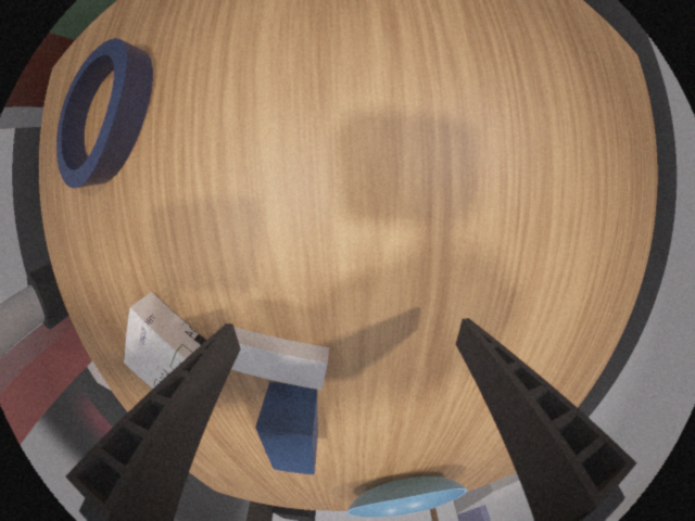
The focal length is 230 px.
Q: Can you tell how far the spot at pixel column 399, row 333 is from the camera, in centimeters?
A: 12.4 centimetres.
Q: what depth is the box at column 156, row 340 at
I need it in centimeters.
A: 10 centimetres.
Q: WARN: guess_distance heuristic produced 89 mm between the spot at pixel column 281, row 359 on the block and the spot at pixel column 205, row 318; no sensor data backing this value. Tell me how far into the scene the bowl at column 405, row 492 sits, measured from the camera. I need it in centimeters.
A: 16.6 centimetres.
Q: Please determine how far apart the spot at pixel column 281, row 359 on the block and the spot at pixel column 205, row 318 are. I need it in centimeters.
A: 5.4 centimetres.
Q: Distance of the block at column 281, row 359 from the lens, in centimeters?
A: 11.4 centimetres.
